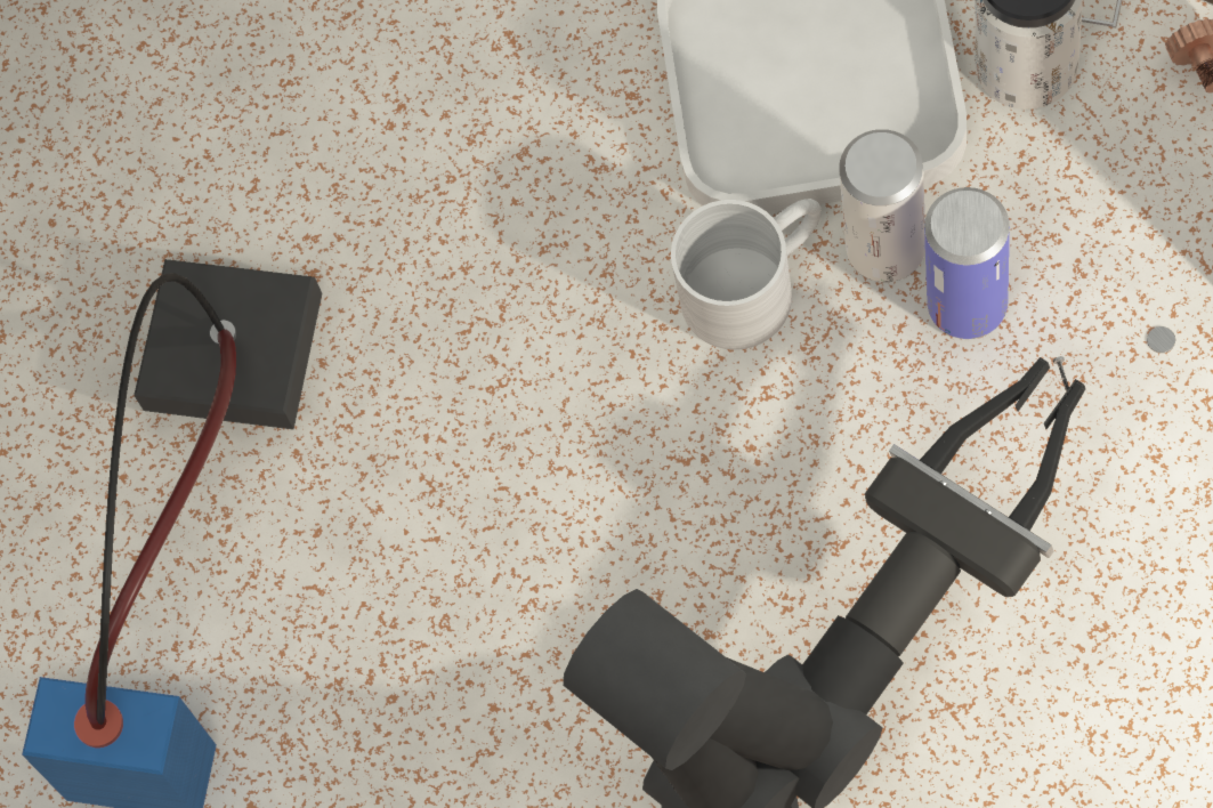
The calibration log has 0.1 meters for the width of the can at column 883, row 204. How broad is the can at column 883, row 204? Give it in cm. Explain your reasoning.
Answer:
True span = 10.0 cm (as stated)
No estimate is needed, so the answer is 10.0 cm.
